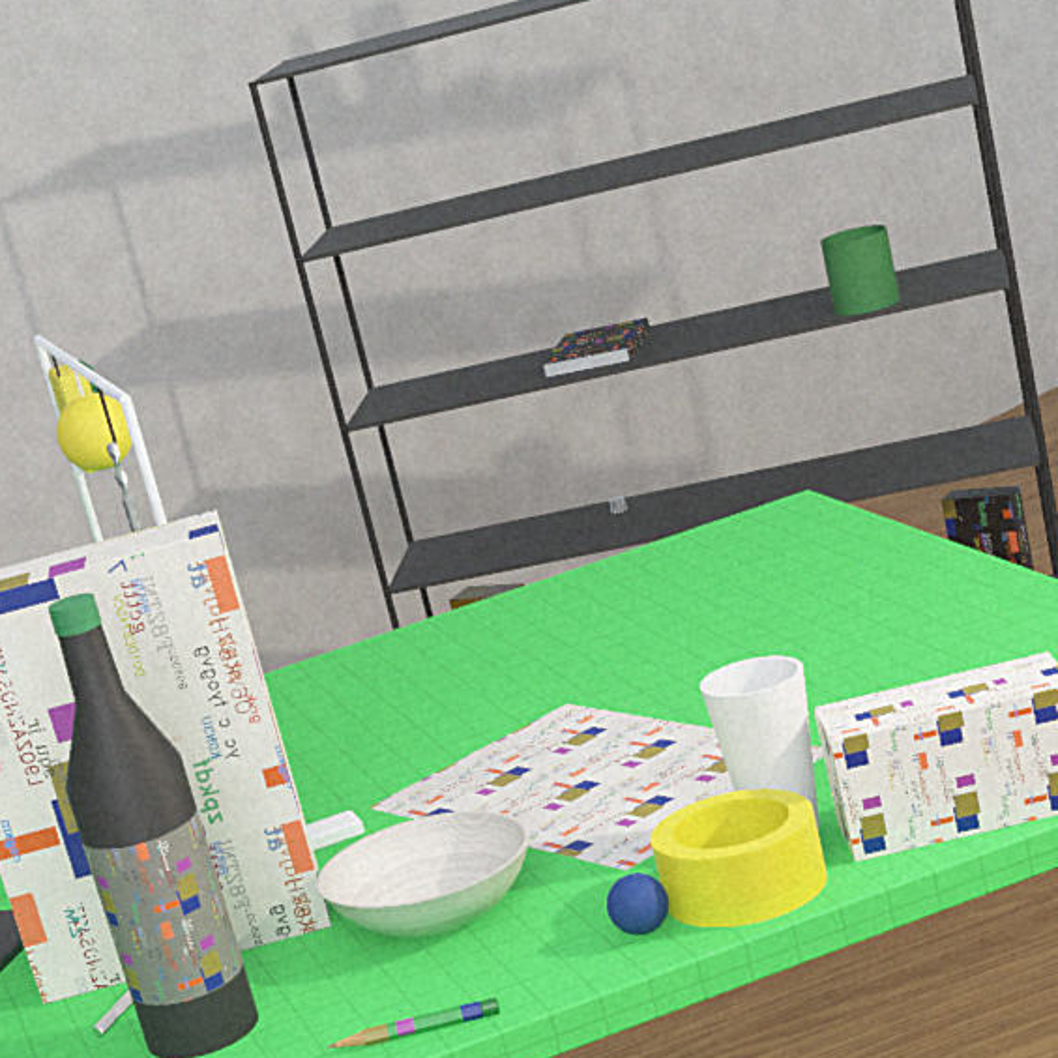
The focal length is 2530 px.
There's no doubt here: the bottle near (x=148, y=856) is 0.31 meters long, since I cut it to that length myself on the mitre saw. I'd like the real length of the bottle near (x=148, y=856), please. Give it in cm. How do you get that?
Physical size: about 31.0 cm (given)
Answer: 31.0 cm
